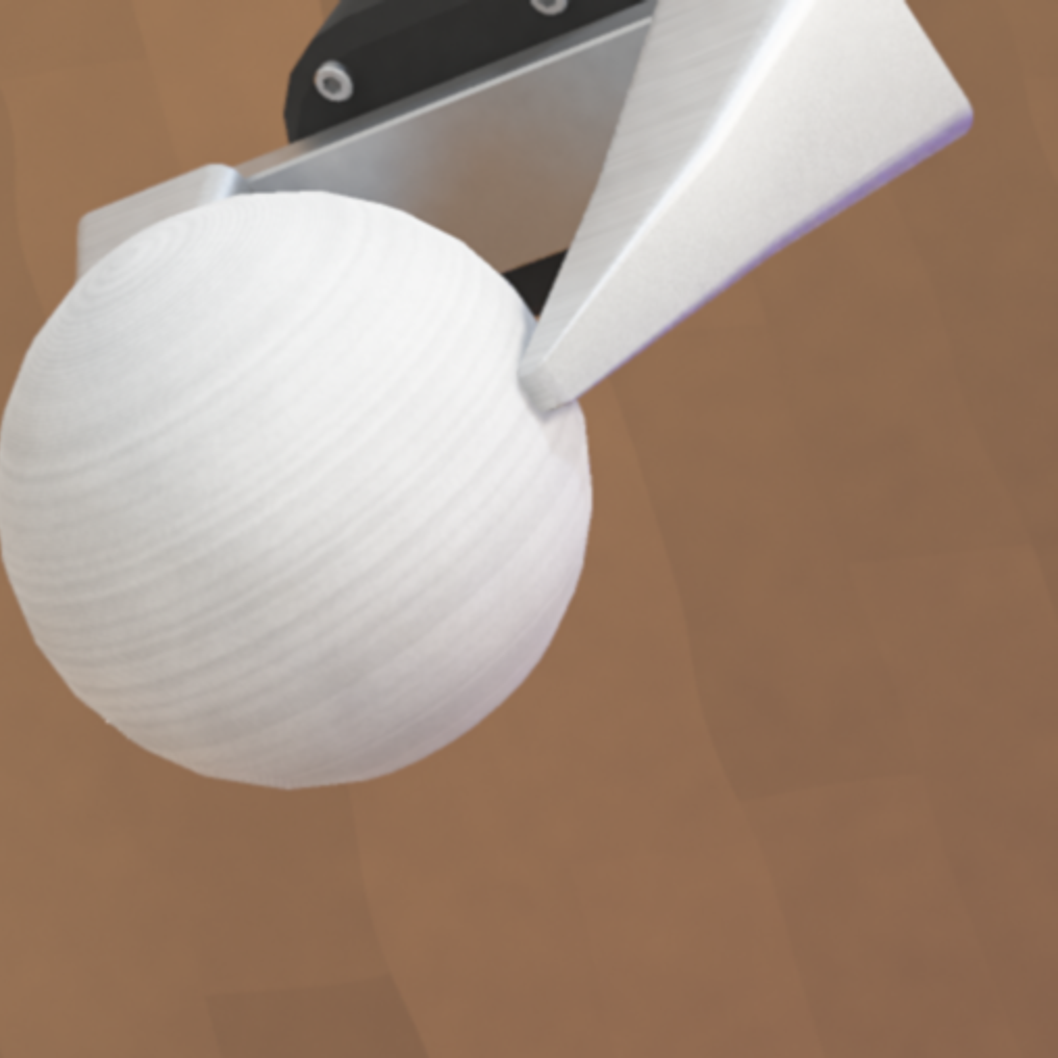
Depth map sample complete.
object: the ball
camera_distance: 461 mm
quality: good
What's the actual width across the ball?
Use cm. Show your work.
Distance from the camera = 46.1 cm (from the question)
Edge pixels: (29, 624), (516, 374)
Apparent size = √((516 - 29)² + (624 - 374)²) = 547 px
Focal length ≈ 5500 px
Actual size = distance from the camera · apparent size / focal length = 46.1 · 547 / 5500 = 4.6 cm
